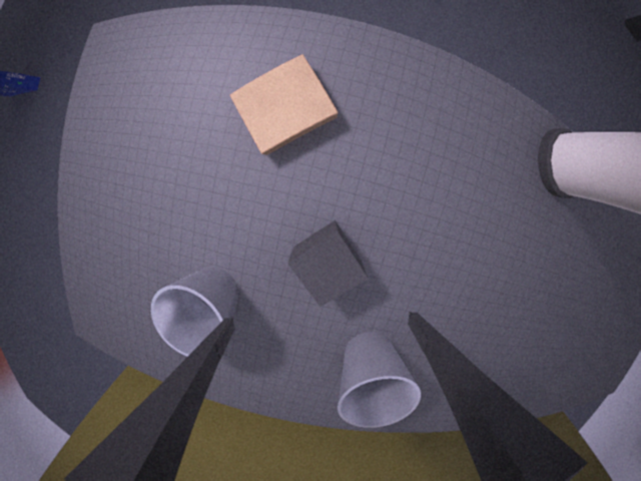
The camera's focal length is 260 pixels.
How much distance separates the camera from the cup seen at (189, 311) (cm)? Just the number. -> 26
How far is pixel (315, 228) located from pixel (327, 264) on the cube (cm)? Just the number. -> 5.4
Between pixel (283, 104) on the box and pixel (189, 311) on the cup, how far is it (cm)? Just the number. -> 23.3
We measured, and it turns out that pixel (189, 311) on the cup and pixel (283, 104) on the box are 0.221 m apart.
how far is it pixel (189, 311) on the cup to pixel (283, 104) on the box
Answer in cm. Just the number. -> 22.1
